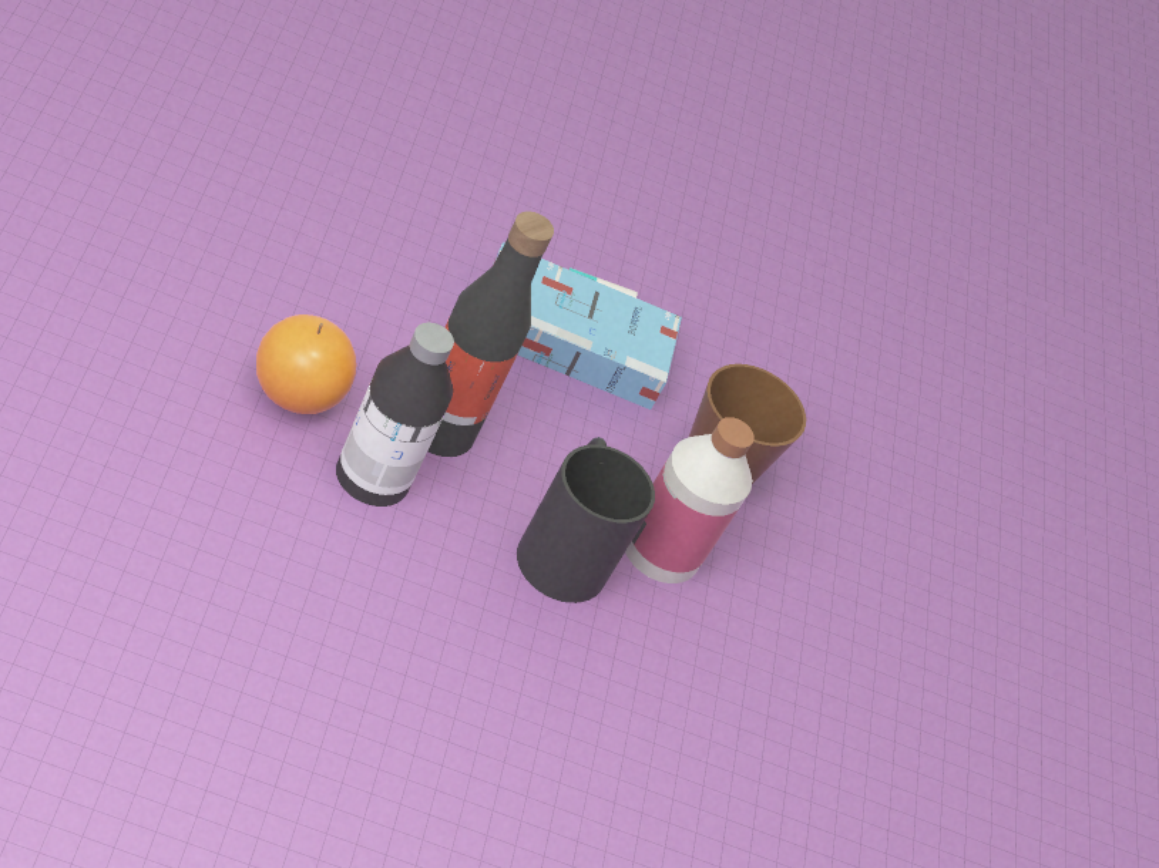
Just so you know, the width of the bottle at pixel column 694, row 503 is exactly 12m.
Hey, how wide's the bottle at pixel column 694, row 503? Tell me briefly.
12m can't be right. It looks like about 0.07m.
